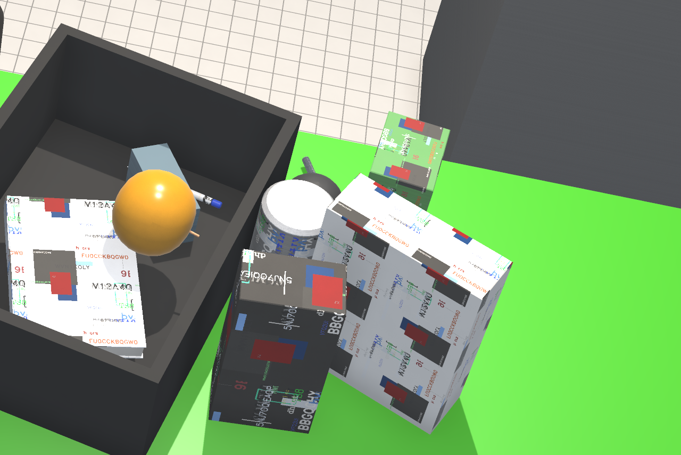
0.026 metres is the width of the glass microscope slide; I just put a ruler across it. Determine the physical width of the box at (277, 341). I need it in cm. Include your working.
Distance from the camera ≈ 178.3 cm
Endpoints: (222, 328), (332, 355)
Size in the image = √((332 − 222)² + (355 − 328)²) = 113 px
Focal length ≈ 1990 px
Physical size = distance from the camera × size in the image ÷ focal length = 178.3 × 113 ÷ 1990 = 10.1 cm
